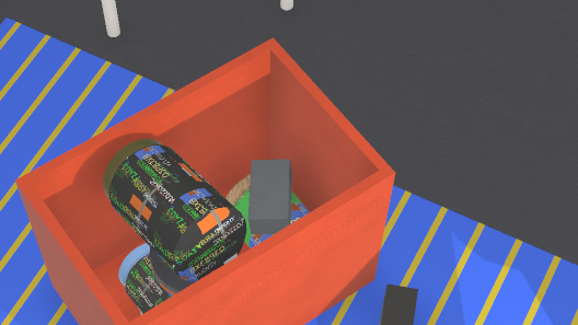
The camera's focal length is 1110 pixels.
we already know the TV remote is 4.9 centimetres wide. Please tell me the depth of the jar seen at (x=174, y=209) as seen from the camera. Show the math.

Actual span ≈ 8.0 cm
Endpoints: (143, 237), (203, 178)
Span in pixels = sqrt((203 - 143)^2 + (237 - 178)^2) = 84 px
Depth = focal length * actual span / span in pixels = 1110 * 8.0 / 84 = 105.7 cm
